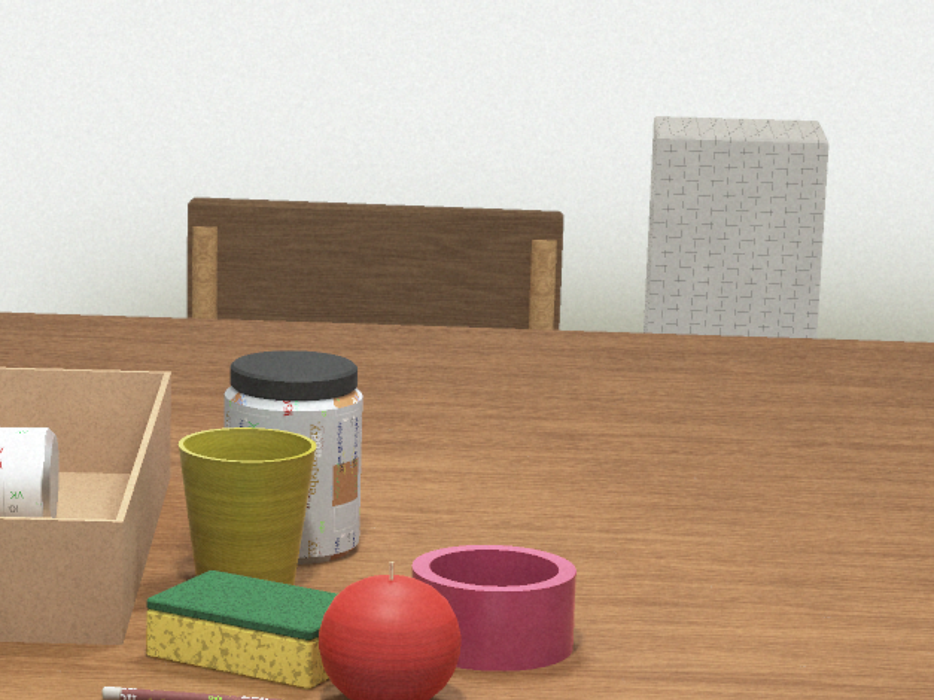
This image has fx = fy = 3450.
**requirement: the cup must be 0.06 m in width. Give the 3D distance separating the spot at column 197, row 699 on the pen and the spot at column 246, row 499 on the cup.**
0.2 m

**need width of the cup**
0.07 m

